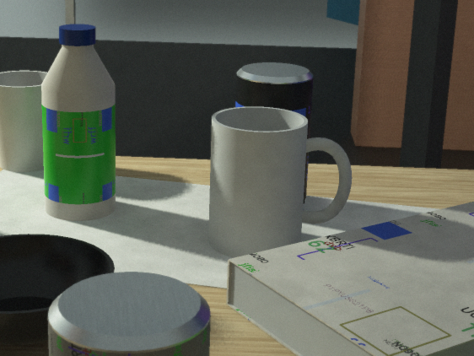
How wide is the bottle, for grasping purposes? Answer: 6 centimetres
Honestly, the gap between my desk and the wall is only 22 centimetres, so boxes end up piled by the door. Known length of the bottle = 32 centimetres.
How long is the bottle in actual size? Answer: 32 centimetres
